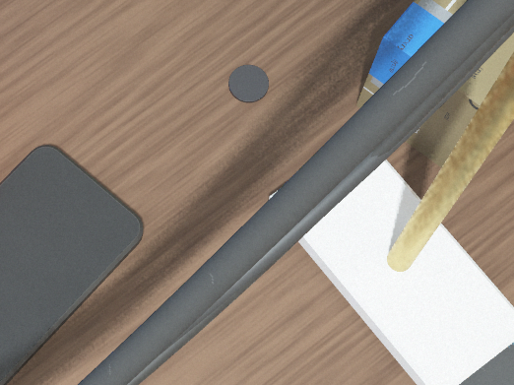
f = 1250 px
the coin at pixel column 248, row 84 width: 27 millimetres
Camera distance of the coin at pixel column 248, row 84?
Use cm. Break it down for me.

Actual span = 2.7 cm (from the question)
Endpoints: (228, 84), (268, 84)
Apparent span = 268 - 228 = 40 px
Depth = focal length * actual span / apparent span = 1250 * 2.7 / 40 = 84.4 cm
